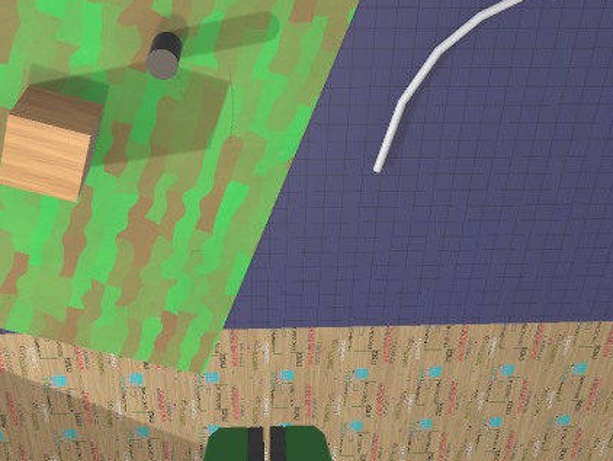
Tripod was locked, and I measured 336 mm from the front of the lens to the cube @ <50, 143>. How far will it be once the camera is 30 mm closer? 306 mm.
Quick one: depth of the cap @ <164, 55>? About 329 mm.
